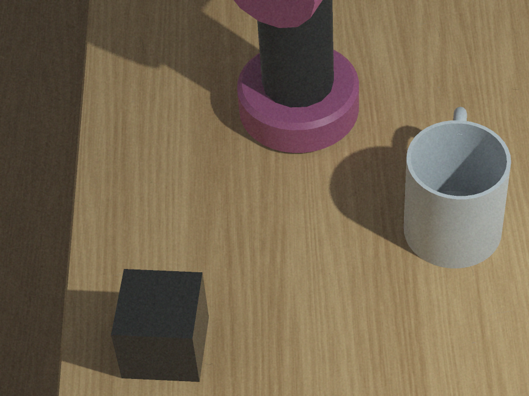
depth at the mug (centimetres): 107.9
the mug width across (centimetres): 7.3
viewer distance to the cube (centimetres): 95.7
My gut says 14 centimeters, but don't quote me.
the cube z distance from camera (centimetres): 95.7
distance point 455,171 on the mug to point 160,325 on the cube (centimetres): 26.4
